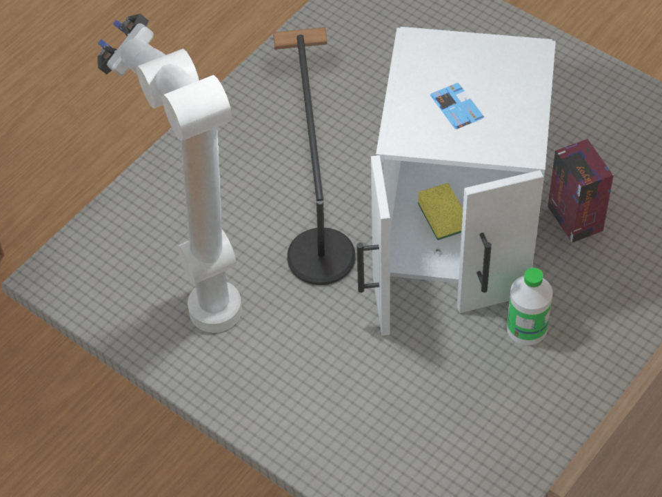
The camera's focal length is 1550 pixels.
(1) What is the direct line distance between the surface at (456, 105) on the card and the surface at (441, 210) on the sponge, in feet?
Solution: 0.9
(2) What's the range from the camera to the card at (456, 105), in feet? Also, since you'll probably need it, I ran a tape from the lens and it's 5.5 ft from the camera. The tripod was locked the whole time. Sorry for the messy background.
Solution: 5.5
